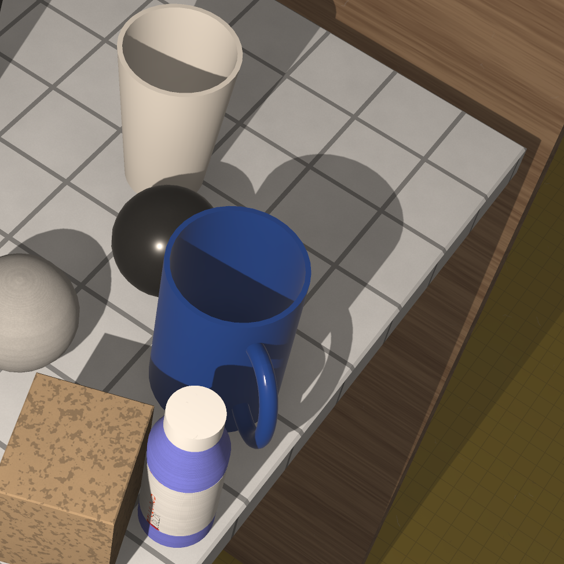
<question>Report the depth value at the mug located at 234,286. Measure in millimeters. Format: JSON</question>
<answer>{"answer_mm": 856}</answer>
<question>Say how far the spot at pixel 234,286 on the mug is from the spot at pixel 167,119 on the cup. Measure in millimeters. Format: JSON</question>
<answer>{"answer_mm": 104}</answer>
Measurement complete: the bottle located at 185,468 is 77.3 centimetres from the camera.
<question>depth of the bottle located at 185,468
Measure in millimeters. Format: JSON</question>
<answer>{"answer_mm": 773}</answer>
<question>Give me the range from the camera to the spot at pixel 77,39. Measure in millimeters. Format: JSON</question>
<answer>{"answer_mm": 1053}</answer>
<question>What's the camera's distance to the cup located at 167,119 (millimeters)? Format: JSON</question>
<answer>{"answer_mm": 899}</answer>
